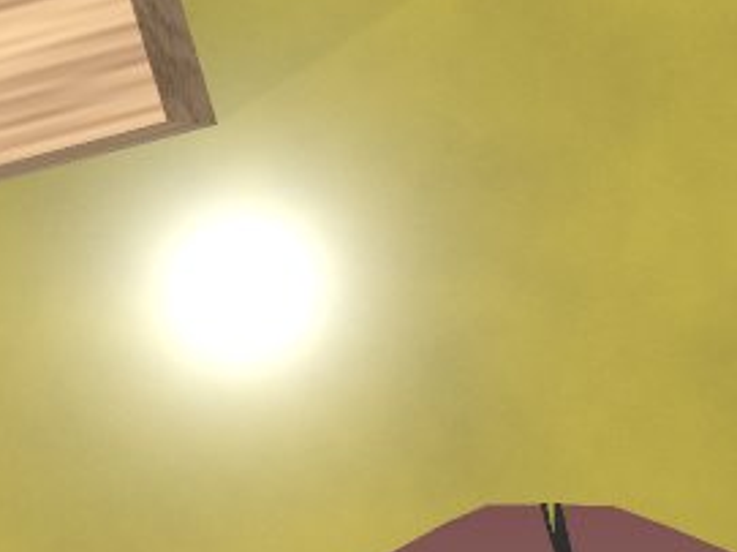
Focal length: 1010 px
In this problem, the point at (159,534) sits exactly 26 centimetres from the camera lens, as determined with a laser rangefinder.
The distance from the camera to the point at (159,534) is 26 centimetres.
